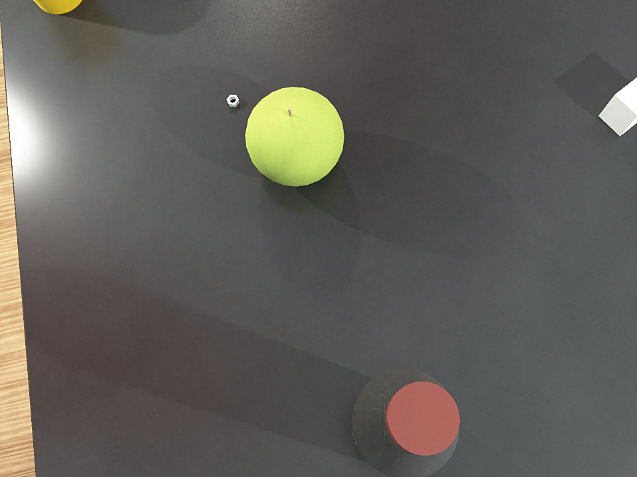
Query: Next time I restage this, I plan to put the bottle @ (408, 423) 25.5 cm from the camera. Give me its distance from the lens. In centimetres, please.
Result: 26.2 cm
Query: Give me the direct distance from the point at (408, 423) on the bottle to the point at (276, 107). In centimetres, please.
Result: 29.8 cm
